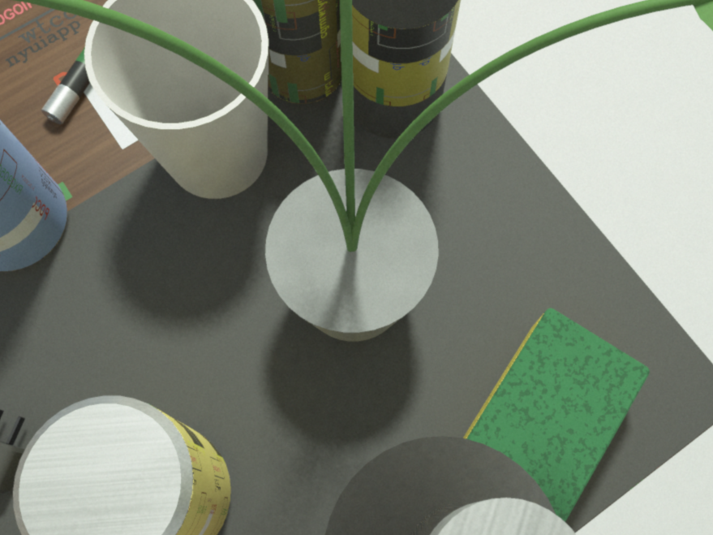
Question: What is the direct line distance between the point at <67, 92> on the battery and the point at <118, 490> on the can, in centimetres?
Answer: 27

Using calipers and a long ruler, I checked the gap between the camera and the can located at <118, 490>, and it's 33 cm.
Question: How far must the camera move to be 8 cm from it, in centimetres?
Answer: 25

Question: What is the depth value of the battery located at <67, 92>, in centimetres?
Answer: 50

